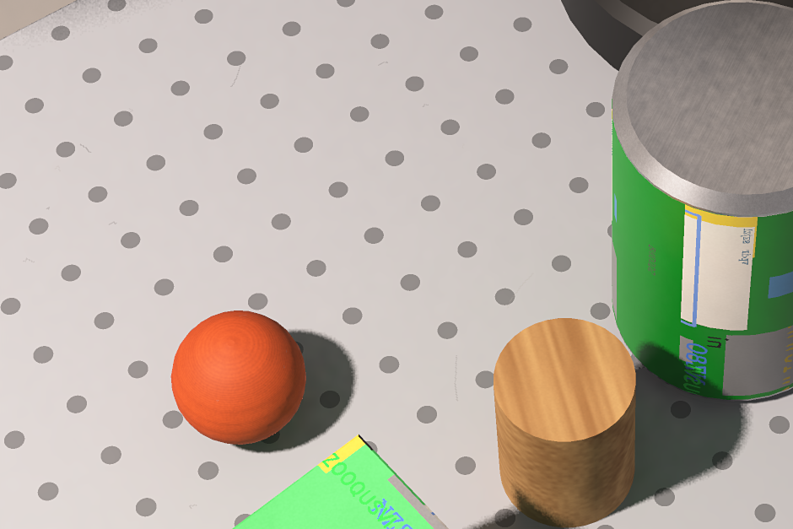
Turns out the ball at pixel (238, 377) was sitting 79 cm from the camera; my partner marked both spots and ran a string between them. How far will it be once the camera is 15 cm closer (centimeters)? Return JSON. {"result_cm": 64}
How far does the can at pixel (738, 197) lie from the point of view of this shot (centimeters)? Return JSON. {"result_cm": 73.7}
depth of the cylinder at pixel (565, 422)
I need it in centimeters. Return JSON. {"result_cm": 76.3}
